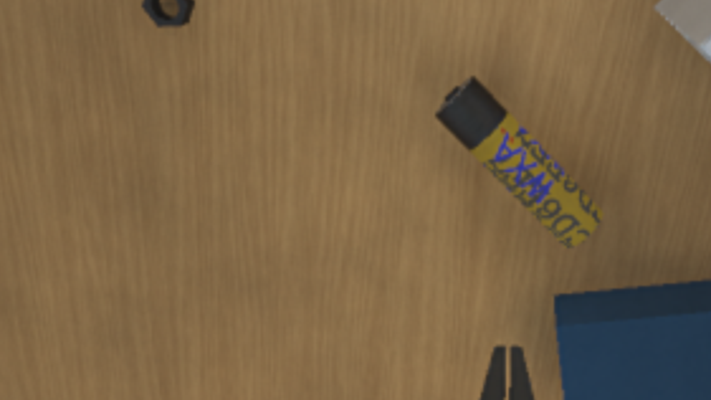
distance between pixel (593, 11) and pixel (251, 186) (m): 0.134
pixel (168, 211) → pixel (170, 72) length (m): 0.051
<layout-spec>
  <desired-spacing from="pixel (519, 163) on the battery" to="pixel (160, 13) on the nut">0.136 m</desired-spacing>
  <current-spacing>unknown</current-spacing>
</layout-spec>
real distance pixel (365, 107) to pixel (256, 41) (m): 0.041
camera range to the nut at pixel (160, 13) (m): 0.273
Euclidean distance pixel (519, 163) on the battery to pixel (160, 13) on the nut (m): 0.125
